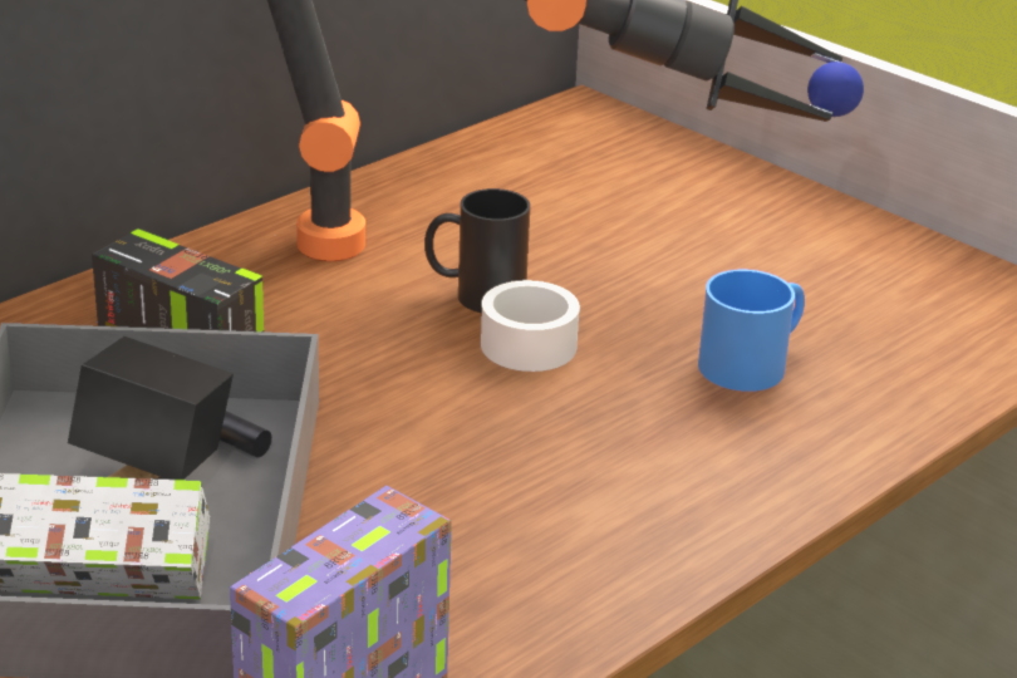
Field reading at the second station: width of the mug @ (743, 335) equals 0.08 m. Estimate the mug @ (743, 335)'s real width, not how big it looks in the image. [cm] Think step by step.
Physical size ~ 8.0 cm (as stated)
No estimate is needed, so the answer is 8.0 cm.
